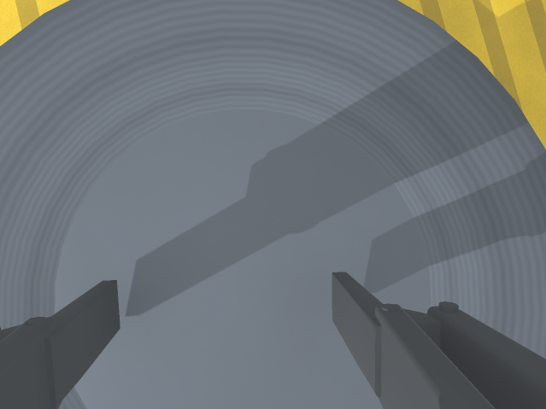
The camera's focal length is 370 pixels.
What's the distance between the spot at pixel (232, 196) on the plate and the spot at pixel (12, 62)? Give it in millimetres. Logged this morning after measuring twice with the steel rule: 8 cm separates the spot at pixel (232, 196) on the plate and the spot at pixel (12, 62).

80 millimetres

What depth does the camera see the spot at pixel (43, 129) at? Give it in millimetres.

113 millimetres

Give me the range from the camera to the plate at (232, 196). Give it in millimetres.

125 millimetres

